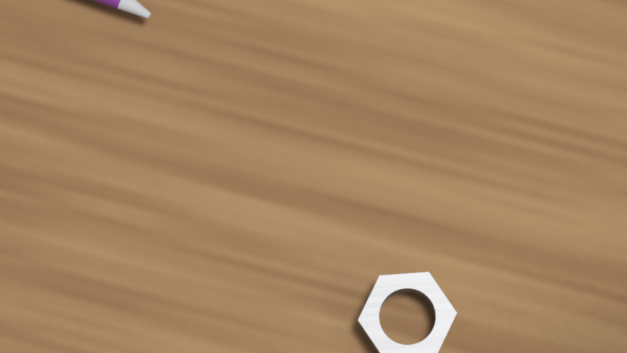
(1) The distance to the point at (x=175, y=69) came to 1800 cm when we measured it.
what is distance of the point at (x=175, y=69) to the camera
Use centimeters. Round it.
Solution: 1800 cm can't be right. It looks like about 61 cm.
